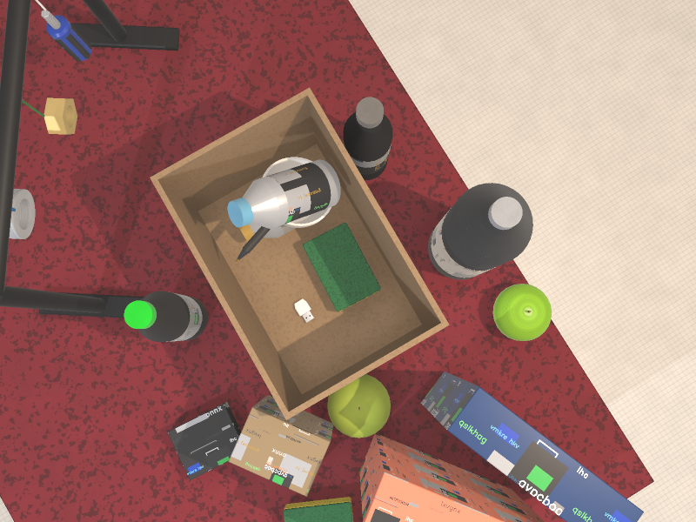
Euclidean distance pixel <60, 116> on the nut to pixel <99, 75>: 27 centimetres
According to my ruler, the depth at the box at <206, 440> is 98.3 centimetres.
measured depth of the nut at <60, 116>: 81.1 centimetres
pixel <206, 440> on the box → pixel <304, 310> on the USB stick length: 21.2 centimetres
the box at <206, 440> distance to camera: 98.3 centimetres
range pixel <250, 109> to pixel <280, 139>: 14.6 centimetres
